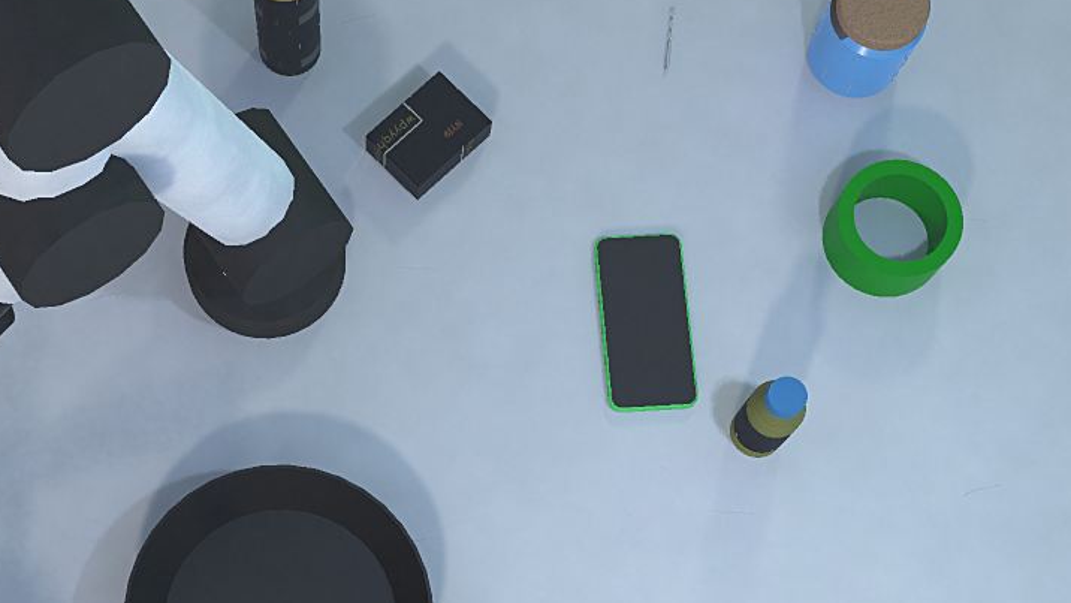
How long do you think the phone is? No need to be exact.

15 centimeters

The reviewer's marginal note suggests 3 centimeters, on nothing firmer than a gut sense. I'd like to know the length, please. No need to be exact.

15 centimeters

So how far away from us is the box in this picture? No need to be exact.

143 centimeters

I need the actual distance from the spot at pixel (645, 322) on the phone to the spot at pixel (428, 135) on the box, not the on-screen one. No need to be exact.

24 centimeters

